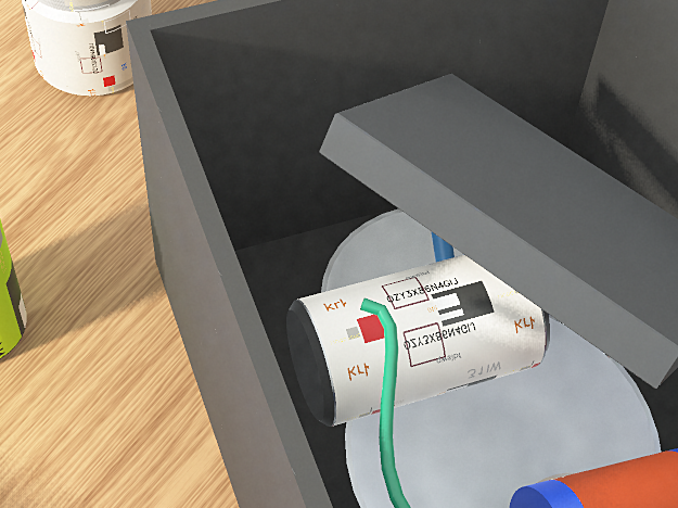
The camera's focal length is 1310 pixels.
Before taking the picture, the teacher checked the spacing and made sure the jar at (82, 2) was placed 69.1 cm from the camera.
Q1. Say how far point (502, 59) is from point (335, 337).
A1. Straight line: 20.2 cm.

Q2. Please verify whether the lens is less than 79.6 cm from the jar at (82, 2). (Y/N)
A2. Y

